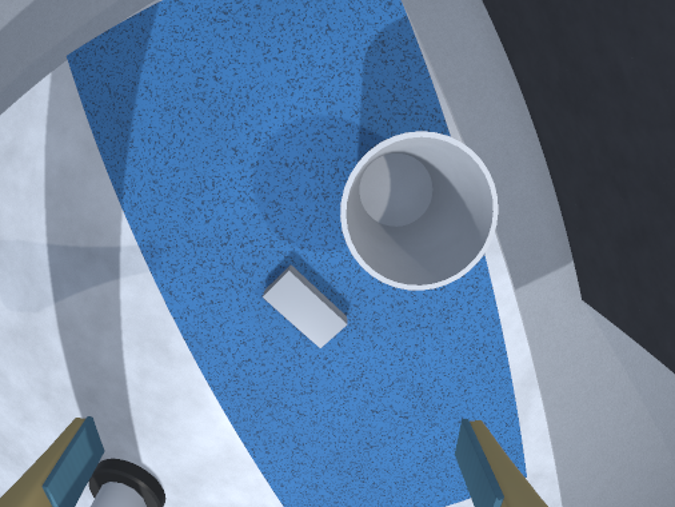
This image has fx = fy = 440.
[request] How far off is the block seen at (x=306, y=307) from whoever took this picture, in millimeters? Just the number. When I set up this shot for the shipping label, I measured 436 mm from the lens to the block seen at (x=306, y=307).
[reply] 436
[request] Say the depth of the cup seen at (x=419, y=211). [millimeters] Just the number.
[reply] 427
